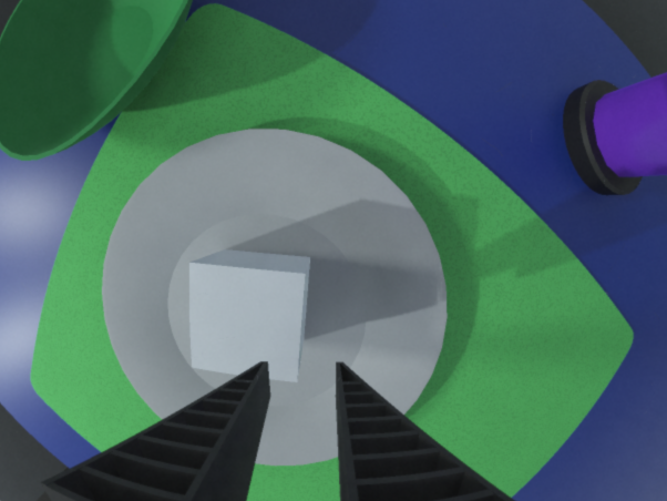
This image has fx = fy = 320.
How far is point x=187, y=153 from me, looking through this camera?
16 centimetres

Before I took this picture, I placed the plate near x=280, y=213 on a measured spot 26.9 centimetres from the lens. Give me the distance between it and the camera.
26.9 centimetres

